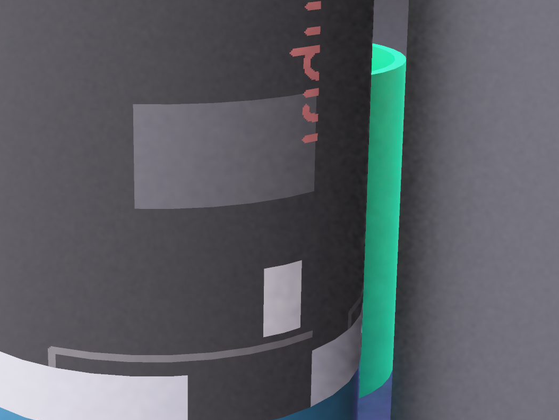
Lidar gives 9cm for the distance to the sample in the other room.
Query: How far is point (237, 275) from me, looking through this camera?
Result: The scene depth at point (237, 275) is 25.5cm.
